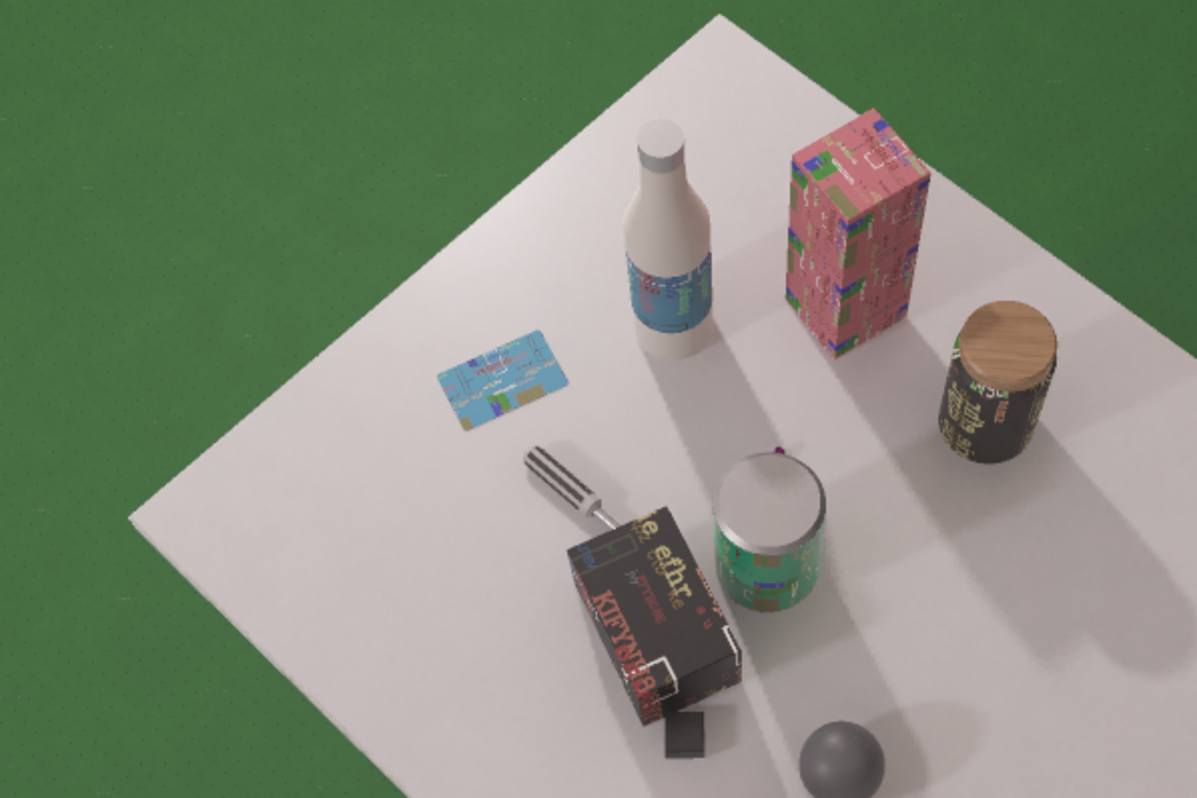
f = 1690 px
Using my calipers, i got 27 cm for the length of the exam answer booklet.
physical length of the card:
8.2 cm
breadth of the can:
7 cm
